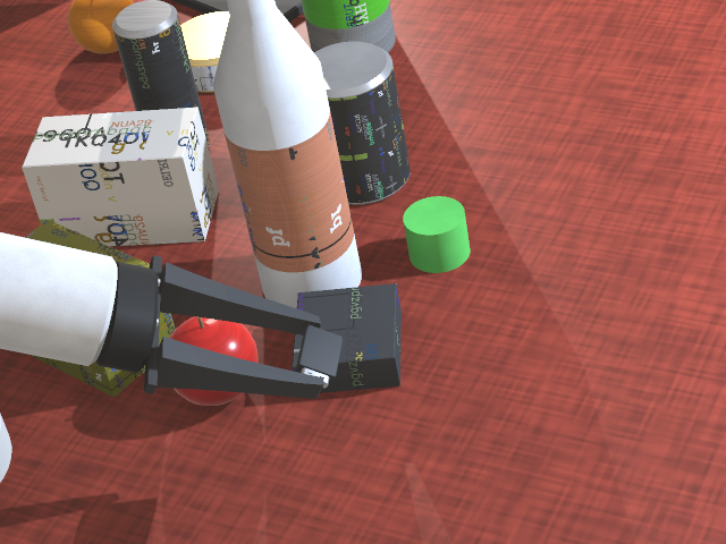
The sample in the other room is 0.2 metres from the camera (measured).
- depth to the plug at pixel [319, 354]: 1.128 metres
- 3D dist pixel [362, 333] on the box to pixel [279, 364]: 0.071 metres
